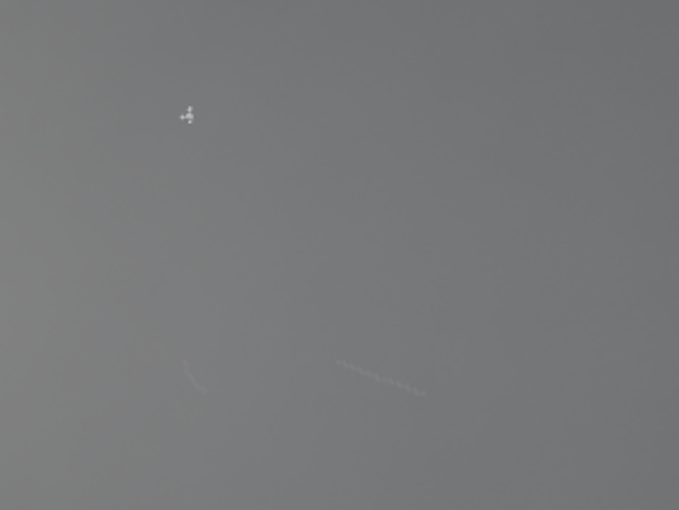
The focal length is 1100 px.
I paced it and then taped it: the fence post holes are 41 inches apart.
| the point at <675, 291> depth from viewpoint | 7 inches. |
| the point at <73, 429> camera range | 9 inches. |
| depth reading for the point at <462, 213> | 8 inches. |
